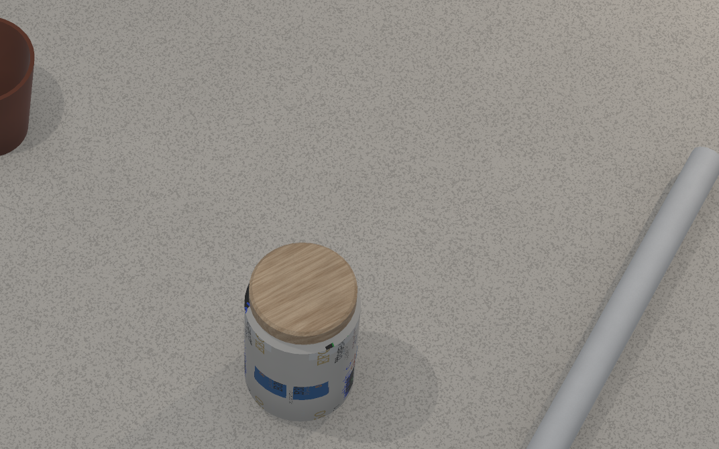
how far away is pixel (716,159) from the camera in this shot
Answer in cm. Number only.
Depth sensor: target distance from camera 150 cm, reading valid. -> 150
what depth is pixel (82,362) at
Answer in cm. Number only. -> 142
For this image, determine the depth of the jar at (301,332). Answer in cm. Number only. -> 130
